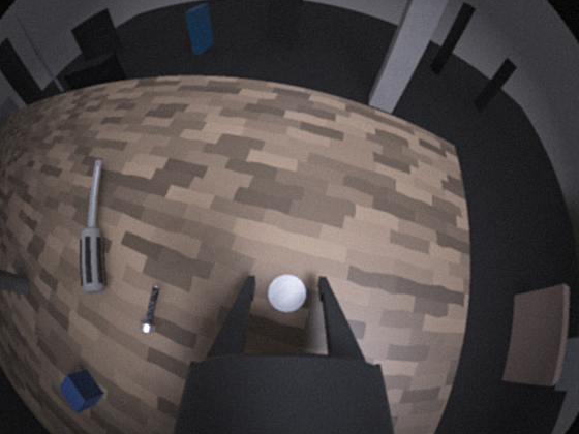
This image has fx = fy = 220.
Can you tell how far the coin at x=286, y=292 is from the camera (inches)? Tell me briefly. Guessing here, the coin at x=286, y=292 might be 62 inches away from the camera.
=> About 5.4 inches from the camera.
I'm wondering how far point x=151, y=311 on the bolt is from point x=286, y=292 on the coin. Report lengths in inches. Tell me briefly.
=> I'd say 3.8 inches.
